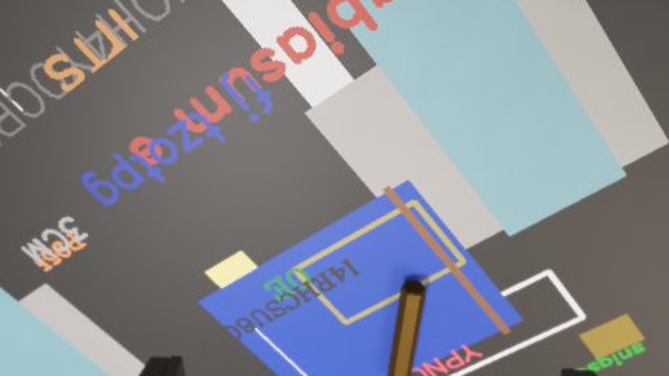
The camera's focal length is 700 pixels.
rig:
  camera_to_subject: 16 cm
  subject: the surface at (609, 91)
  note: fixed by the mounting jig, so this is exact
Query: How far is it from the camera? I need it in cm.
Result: 16 cm.
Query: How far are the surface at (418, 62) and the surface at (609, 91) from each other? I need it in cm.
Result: 4.5 cm.
